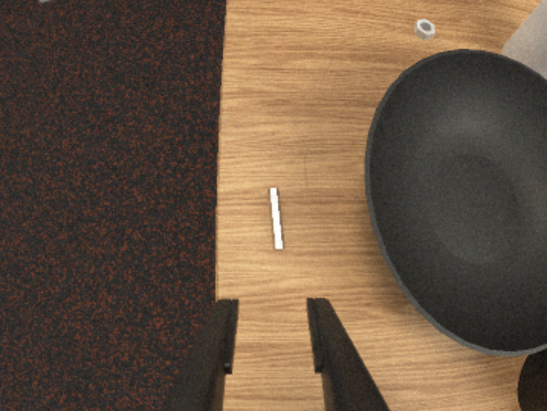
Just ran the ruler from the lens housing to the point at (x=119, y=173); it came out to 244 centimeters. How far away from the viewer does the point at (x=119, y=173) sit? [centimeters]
244

